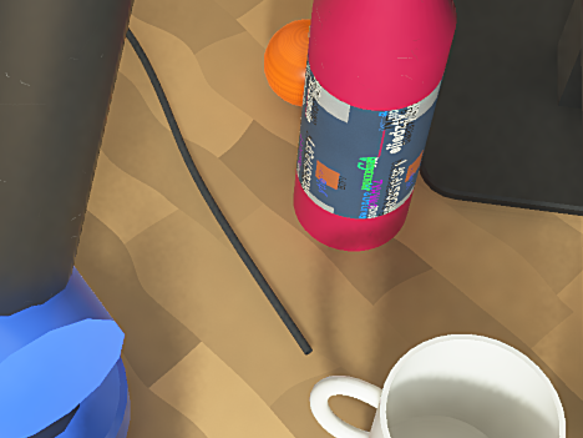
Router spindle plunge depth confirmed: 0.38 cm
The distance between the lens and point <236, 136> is 80 cm.
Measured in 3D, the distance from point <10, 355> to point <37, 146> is 11 cm.
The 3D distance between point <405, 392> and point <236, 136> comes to 24 cm.
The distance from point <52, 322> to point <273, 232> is 26 cm.
